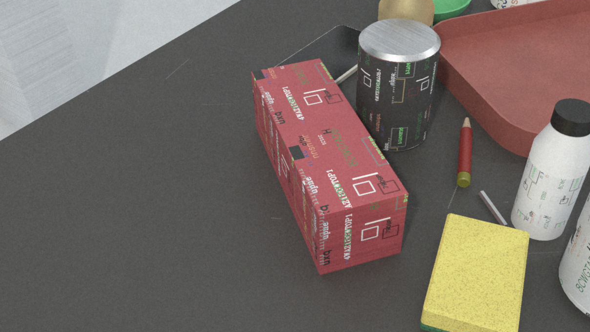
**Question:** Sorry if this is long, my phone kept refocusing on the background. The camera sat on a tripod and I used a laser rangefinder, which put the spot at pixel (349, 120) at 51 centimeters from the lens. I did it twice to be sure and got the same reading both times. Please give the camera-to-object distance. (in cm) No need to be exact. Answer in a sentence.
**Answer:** Seen from the camera, the spot at pixel (349, 120) lies at a depth of 51 centimeters.

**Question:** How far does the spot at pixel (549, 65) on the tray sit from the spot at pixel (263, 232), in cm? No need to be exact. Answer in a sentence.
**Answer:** As the crow flies, the spot at pixel (549, 65) on the tray to the spot at pixel (263, 232) is 41 centimeters.

